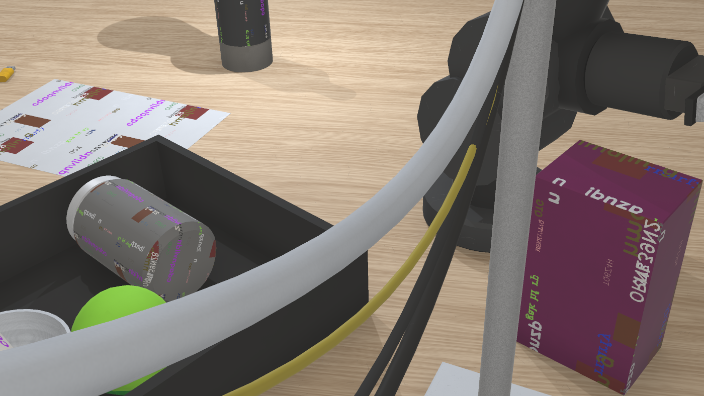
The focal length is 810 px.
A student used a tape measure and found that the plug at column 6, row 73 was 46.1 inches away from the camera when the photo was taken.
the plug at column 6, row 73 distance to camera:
46.1 inches
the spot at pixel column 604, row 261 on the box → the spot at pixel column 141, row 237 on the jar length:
15.2 inches
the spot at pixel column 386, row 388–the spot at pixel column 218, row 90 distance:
33.8 inches
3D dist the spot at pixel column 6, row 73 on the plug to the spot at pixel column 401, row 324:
40.1 inches
